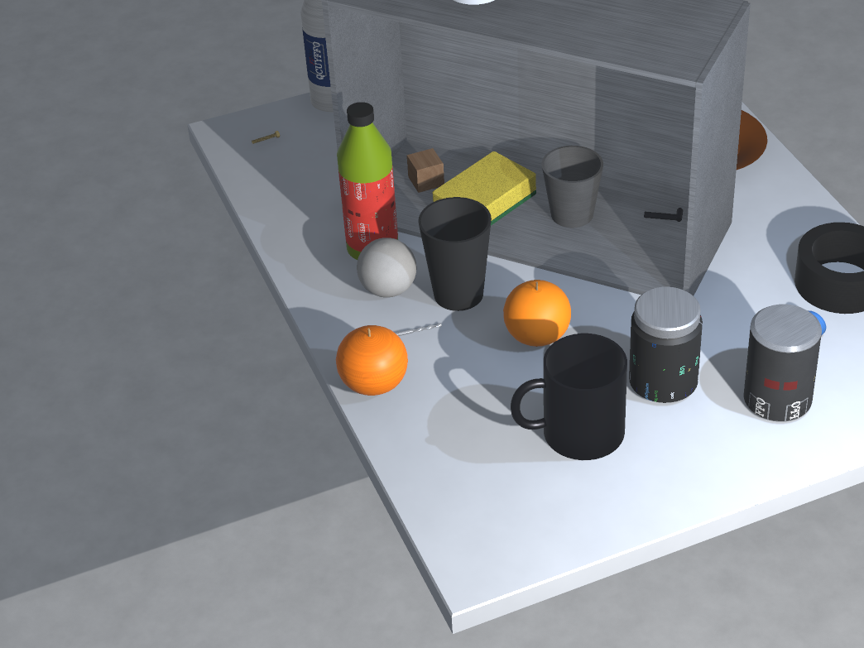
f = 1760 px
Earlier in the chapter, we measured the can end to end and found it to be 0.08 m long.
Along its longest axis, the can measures 0.08 m.
